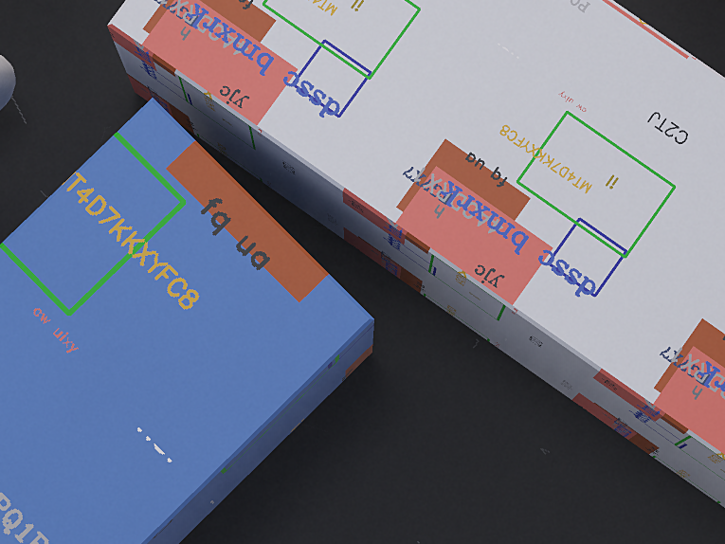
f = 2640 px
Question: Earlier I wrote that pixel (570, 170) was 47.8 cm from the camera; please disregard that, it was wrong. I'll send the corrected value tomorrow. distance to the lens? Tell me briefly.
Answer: The distance between the lens and pixel (570, 170) is 57.6 cm.

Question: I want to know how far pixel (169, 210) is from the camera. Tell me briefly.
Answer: The camera is separated from pixel (169, 210) by 57.8 cm.

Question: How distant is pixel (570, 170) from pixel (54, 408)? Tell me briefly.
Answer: A straight line from pixel (54, 408) to pixel (570, 170) would be 12.3 cm long.

